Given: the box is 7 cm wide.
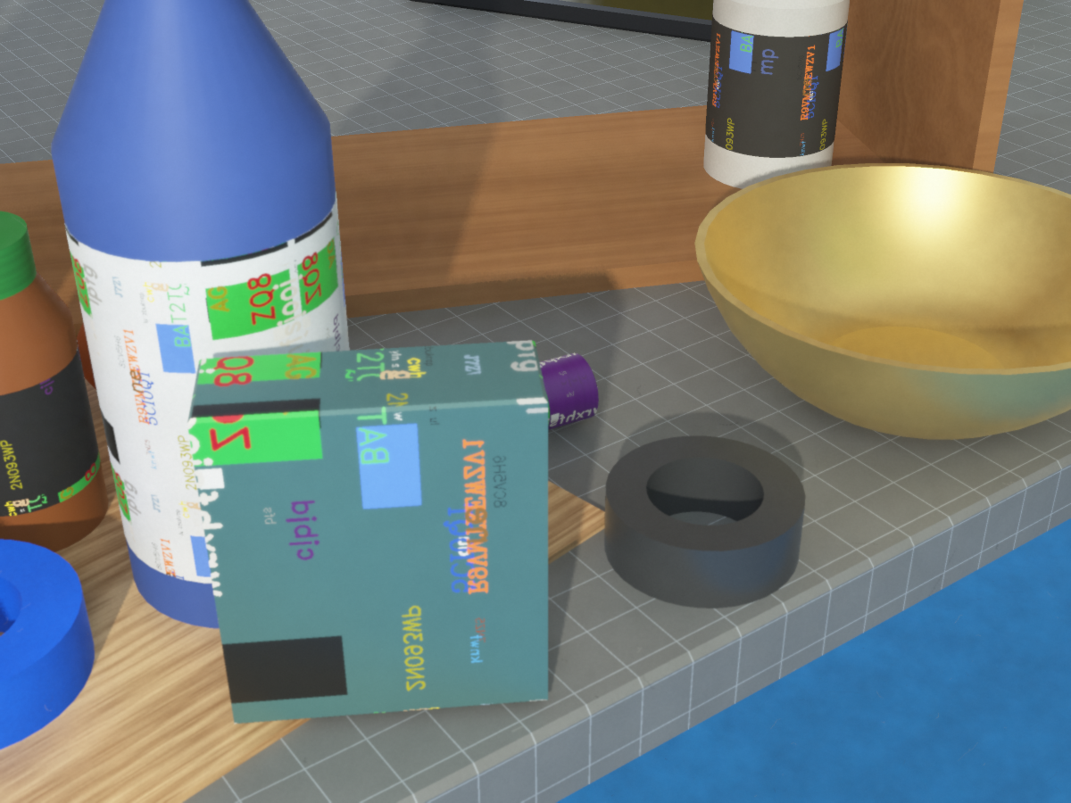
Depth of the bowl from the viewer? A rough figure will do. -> Depth: 48 cm.
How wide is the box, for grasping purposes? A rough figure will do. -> 7 cm
